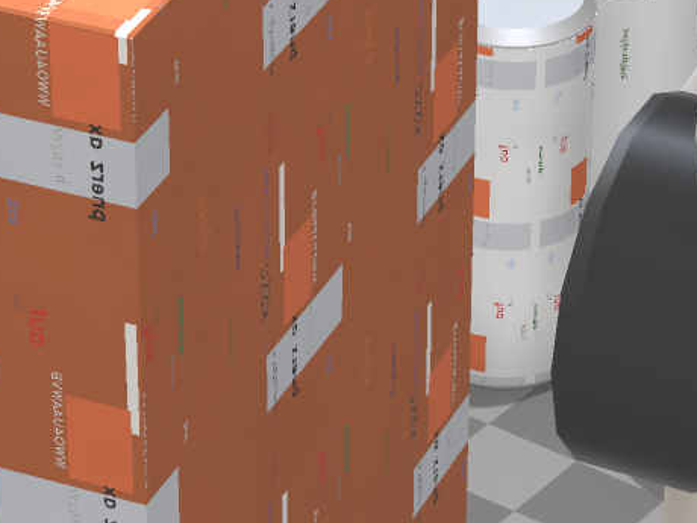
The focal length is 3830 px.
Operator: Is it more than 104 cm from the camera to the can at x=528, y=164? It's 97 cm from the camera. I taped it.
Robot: Nope
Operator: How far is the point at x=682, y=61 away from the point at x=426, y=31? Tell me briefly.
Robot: 21 cm
